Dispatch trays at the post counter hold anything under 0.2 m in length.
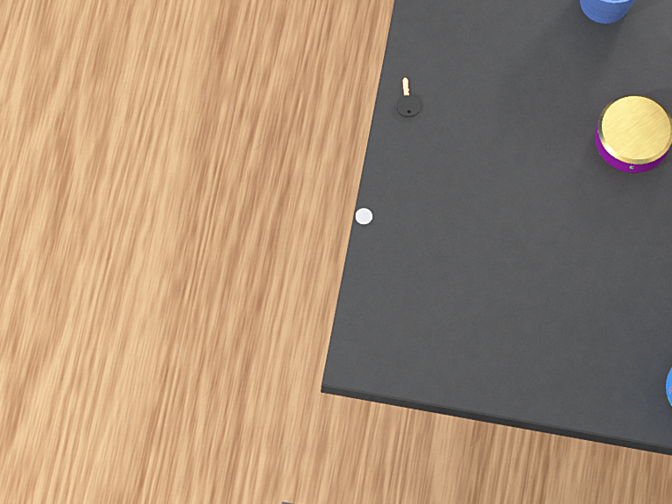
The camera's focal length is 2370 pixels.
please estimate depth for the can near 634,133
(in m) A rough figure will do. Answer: ~2.7 m
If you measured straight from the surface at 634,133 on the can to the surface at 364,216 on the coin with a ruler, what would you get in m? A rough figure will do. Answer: ~0.3 m
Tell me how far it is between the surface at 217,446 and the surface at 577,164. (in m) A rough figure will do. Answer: ~0.8 m
